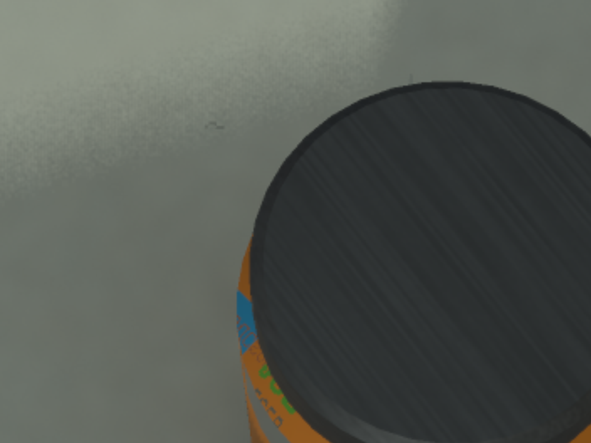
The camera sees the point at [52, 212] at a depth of 43.5 centimeters.
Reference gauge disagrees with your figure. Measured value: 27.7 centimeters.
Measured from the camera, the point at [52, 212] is 27.7 centimeters away.
